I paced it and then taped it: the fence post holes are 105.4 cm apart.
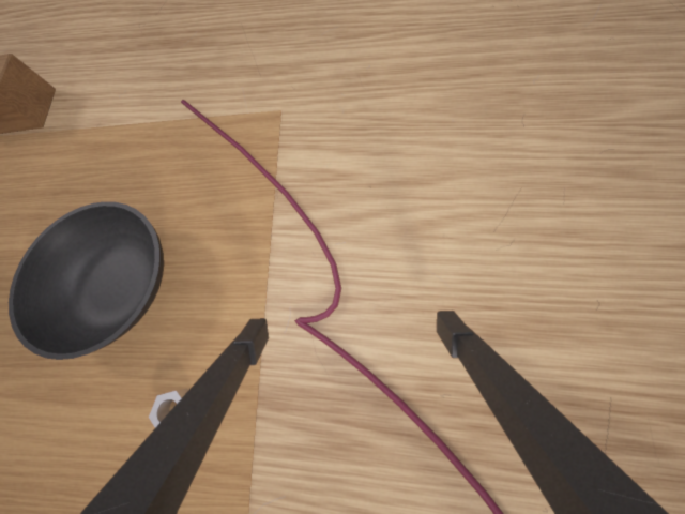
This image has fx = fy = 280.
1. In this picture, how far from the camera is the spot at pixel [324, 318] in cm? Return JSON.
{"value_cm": 16.8}
